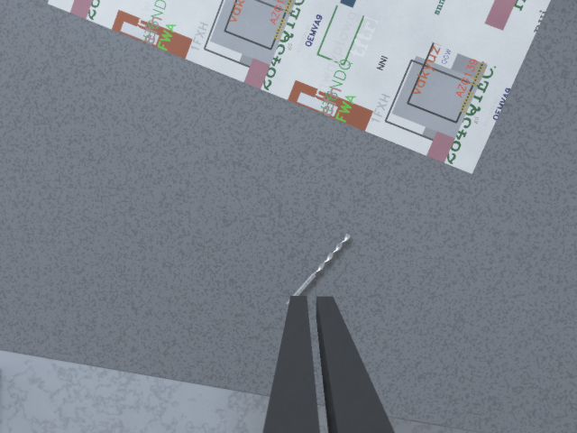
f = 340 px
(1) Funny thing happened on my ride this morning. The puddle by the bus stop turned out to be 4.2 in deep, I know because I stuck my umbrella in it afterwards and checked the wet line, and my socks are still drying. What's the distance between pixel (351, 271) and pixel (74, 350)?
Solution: Going straight from pixel (351, 271) to pixel (74, 350) covers 7.8 in.
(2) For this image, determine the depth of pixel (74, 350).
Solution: The distance between the lens and pixel (74, 350) is 9.3 in.
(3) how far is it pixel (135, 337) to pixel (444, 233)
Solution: A straight line from pixel (135, 337) to pixel (444, 233) would be 8.6 in long.
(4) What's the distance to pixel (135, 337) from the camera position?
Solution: Pixel (135, 337) is at a depth of 9.2 in.
